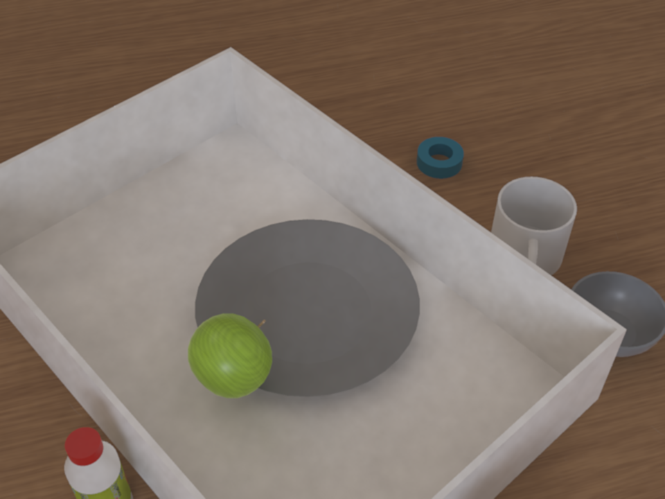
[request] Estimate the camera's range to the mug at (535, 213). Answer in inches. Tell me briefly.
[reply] Somewhere near 41.8 inches.
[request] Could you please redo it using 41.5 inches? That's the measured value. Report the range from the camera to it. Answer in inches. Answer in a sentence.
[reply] That's 41.5 inches.
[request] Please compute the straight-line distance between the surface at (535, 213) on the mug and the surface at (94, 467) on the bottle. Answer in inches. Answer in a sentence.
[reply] I get 22.9 inches.
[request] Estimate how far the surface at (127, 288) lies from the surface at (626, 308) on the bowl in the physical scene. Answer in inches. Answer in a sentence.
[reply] It comes to 22 inches.
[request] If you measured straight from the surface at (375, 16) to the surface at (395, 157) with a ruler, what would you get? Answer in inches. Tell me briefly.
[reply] 12.6 inches
